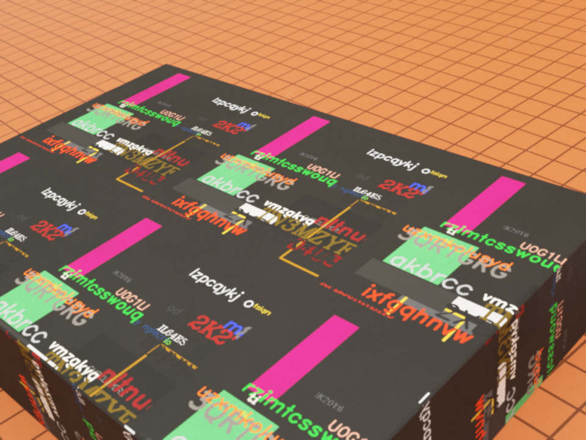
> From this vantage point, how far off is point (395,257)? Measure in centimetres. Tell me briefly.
29.7 cm, roughly.
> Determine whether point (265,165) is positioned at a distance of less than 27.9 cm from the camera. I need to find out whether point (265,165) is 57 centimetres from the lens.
no
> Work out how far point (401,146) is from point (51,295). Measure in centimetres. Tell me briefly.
About 16.5 cm, straight-line.
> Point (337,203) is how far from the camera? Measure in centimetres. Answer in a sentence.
The depth is 33.1 cm.
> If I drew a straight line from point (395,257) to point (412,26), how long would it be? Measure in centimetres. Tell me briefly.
Approximately 36.6 cm.
